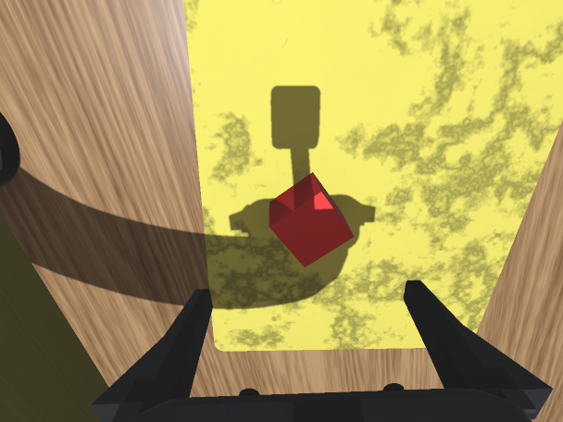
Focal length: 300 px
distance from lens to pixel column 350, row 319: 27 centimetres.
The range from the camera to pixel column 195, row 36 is 17.2 centimetres.
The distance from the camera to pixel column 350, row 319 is 27 centimetres.
